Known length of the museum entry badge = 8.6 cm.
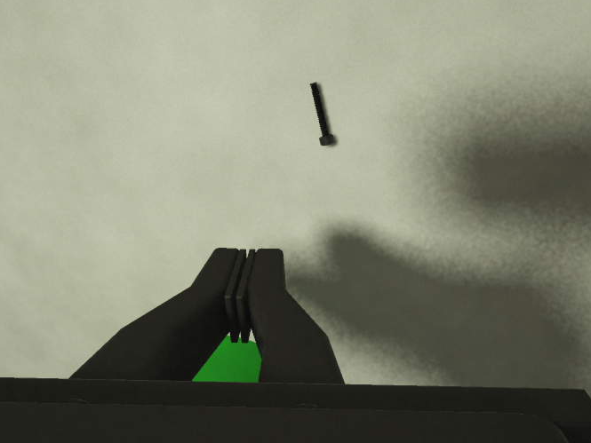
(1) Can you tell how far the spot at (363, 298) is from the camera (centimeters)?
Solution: 17.4
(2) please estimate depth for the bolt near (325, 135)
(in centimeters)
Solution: 13.5
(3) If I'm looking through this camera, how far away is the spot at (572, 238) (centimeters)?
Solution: 14
